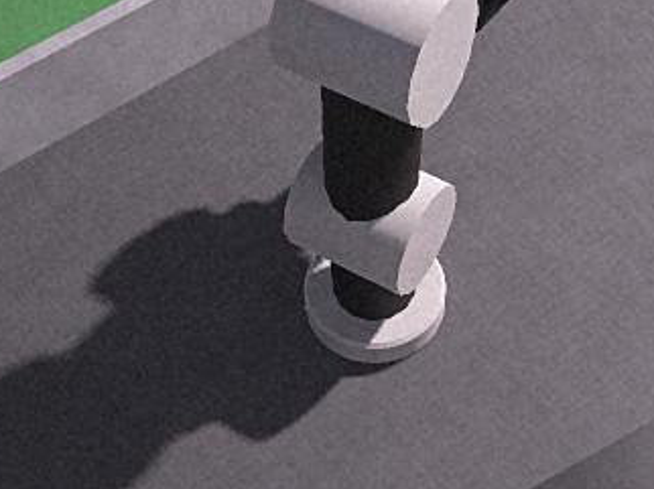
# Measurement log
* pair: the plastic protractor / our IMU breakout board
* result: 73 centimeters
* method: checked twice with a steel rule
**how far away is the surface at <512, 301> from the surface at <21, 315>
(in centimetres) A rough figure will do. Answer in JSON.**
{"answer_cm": 48}

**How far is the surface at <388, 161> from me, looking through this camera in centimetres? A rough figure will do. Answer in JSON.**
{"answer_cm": 84}

